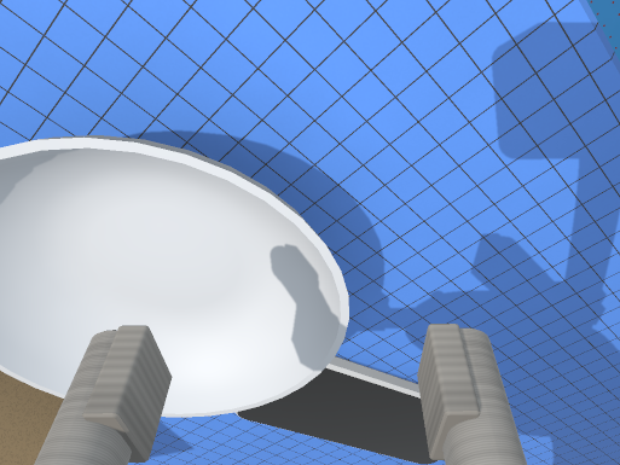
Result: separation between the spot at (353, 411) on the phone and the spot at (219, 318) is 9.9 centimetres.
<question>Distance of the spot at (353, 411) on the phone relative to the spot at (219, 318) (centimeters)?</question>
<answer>9.9 centimetres</answer>
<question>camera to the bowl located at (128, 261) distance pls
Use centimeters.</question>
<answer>About 18.2 centimetres</answer>
